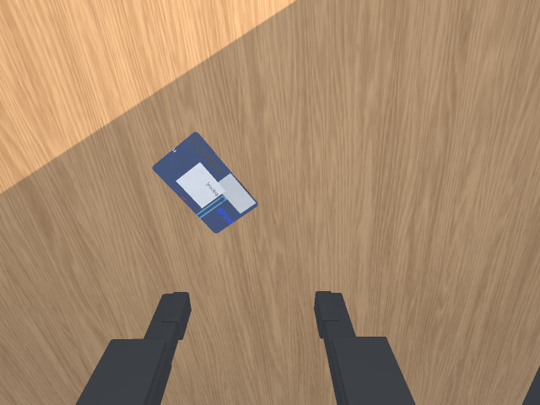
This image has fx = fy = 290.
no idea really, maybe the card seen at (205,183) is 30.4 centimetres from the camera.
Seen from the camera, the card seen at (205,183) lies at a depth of 26.5 centimetres.
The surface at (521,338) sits 35.3 centimetres from the camera.
